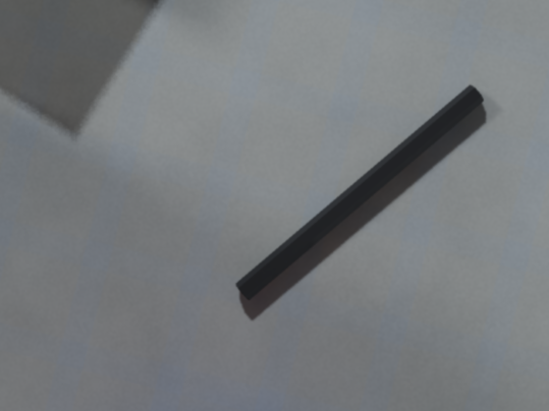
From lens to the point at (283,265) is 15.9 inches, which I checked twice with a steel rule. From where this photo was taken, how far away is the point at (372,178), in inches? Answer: roughly 15.9 inches
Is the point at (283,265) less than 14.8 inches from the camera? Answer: nope
